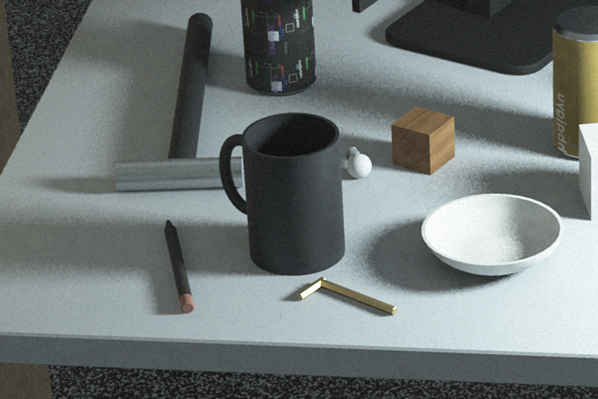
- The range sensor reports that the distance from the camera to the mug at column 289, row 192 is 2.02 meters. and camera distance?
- 2.02 meters.
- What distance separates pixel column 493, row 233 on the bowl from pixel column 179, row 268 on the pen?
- 0.26 meters.
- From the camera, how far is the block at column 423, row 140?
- 2.18 meters.
